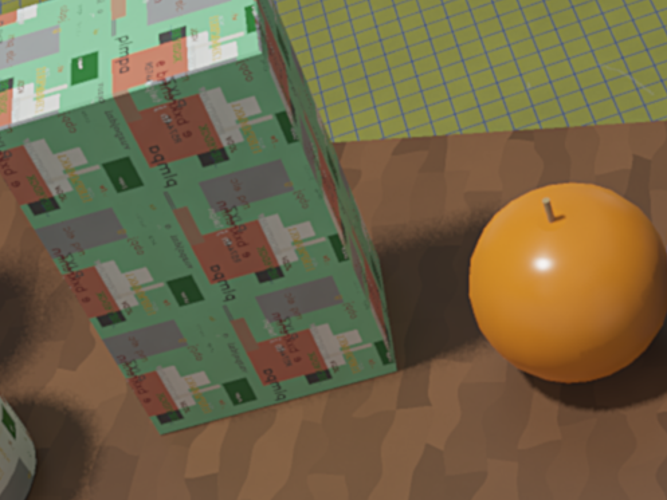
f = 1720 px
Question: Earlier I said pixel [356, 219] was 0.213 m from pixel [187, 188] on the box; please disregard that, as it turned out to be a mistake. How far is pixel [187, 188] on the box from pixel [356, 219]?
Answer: 0.1 m.

